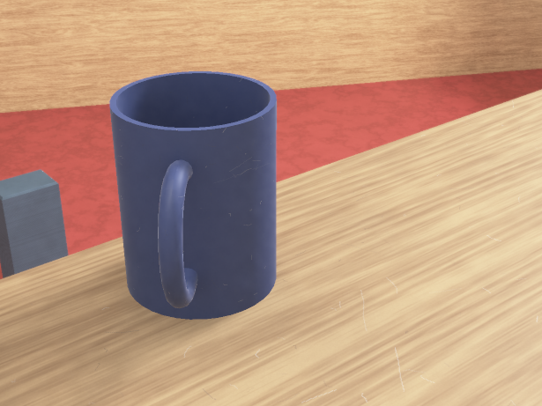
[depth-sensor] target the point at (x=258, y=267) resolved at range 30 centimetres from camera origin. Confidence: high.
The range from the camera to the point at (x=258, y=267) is 30 centimetres.
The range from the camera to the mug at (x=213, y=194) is 27.5 centimetres.
